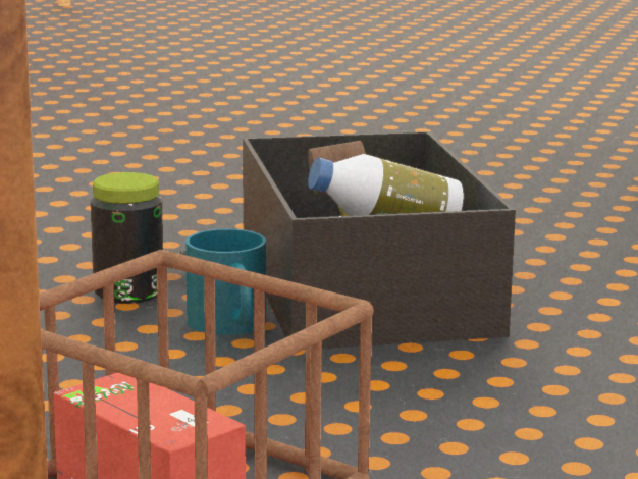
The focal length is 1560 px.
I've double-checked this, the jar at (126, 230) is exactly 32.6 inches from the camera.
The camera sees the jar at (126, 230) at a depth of 32.6 inches.
